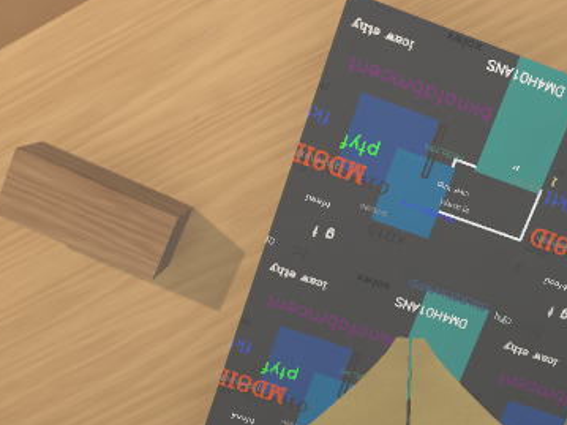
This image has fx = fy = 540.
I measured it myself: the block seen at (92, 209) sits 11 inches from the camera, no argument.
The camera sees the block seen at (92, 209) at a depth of 11 inches.
